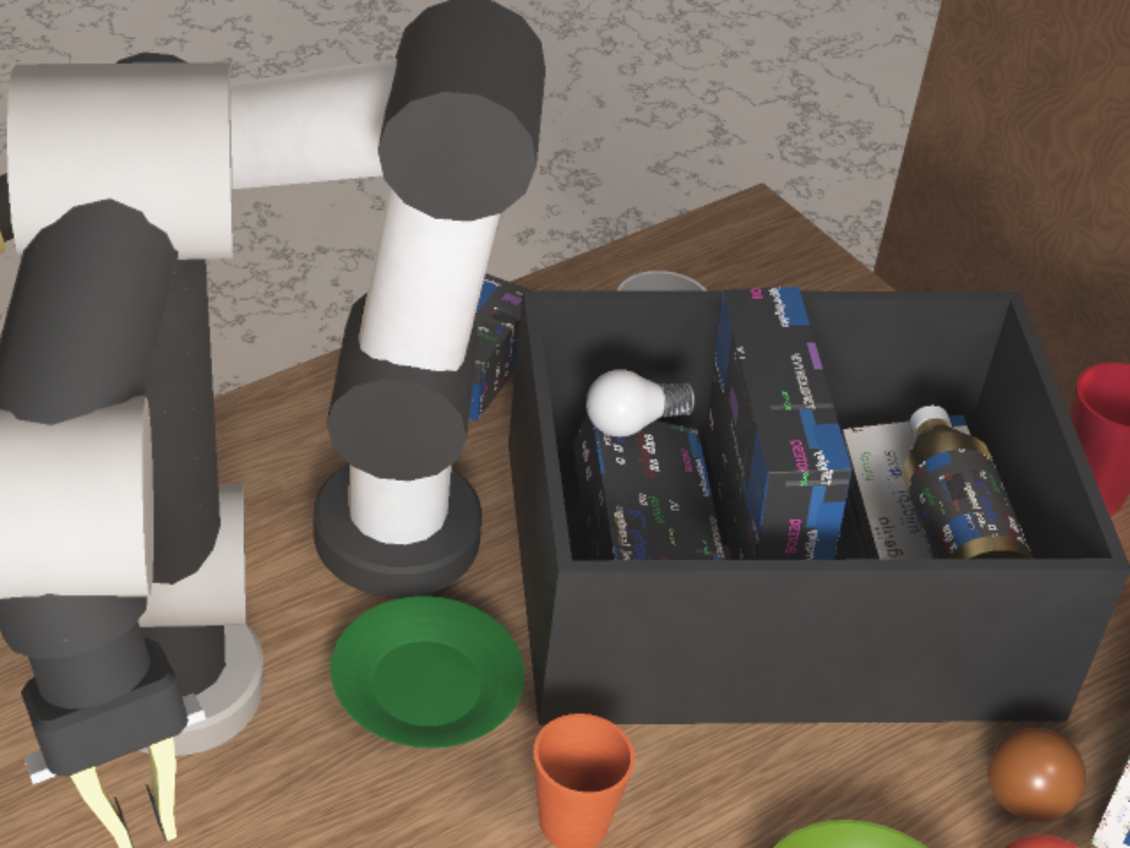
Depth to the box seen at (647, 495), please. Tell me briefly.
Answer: Close to 1.53 m.
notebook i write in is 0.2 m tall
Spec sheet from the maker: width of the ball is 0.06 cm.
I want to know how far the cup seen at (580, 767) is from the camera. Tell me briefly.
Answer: It's roughly 1.44 m from the lens.
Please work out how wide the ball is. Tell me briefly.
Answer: About 0.06 m, going by the photo. Is 0.06 cm a typo?
